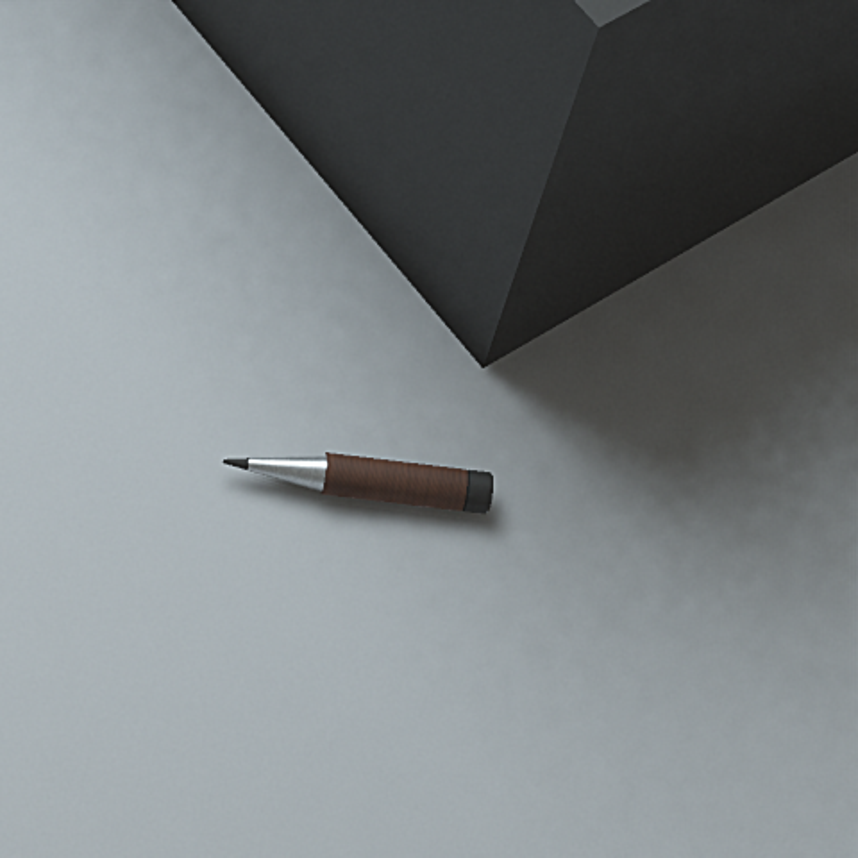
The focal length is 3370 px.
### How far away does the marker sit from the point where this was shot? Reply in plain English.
Close to 1.29 metres.

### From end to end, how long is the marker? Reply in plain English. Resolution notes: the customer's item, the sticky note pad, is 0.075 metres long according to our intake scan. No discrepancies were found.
close to 0.1 metres

